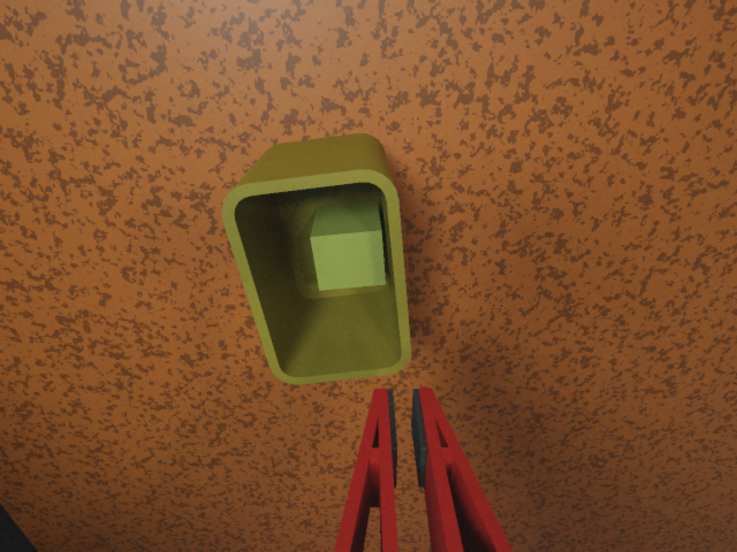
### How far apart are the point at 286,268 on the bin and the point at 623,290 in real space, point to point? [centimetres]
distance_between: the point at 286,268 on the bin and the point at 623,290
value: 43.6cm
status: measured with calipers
43.6 centimetres

